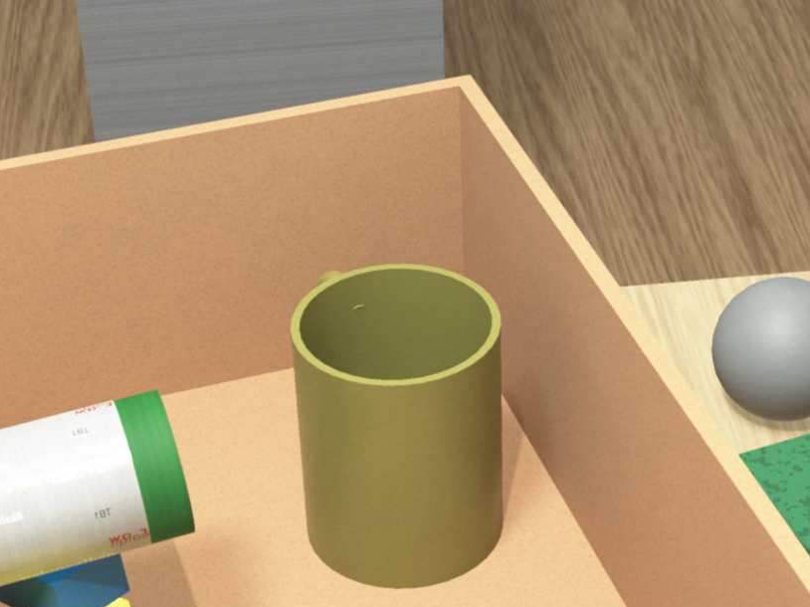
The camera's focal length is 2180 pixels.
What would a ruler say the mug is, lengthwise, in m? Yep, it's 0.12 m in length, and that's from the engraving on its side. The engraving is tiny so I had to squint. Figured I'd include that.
0.12
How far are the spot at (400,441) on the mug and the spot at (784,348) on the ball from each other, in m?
0.17
